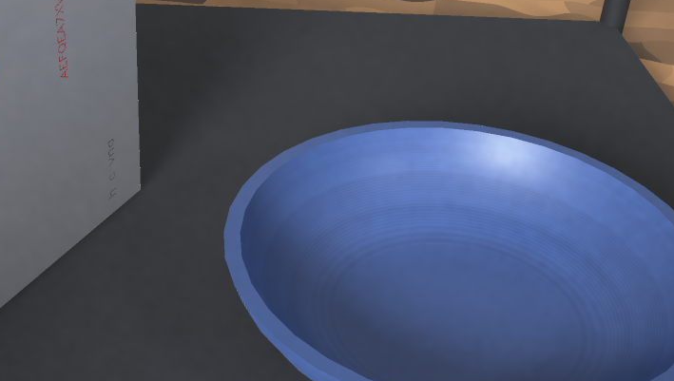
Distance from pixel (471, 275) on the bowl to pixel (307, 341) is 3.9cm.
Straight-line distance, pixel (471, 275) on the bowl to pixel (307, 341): 3.9cm.
